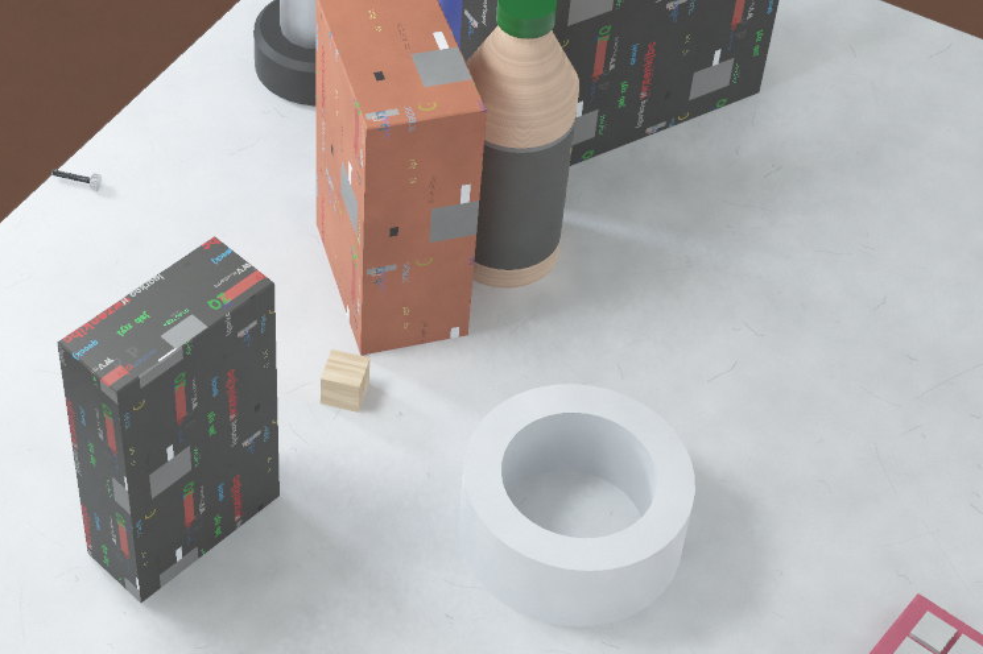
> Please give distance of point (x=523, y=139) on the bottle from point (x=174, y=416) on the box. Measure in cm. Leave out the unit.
25.3
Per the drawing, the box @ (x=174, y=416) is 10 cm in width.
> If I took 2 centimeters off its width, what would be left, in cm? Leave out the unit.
8
